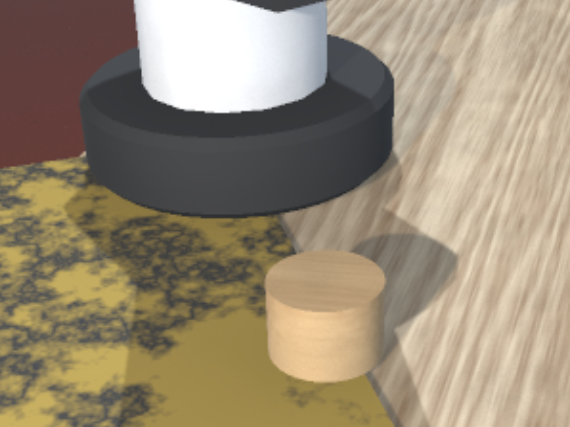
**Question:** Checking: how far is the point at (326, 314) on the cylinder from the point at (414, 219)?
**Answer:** roughly 4.7in

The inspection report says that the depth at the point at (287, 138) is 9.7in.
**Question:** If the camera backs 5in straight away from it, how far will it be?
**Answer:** 14.7in

